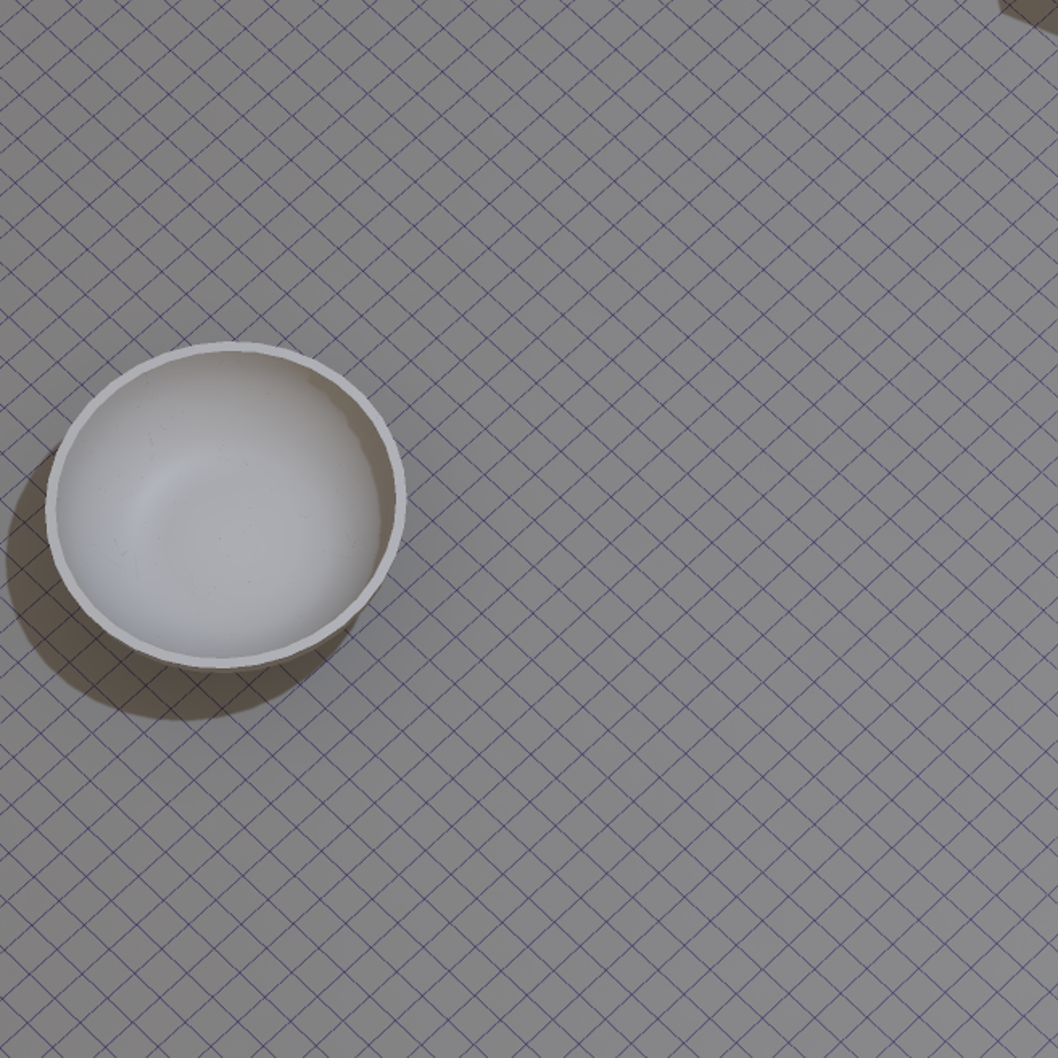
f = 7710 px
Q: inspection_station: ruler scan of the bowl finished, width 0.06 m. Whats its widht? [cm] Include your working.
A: Physical size ≈ 6.0 cm (as stated)
Answer: 6.0 cm
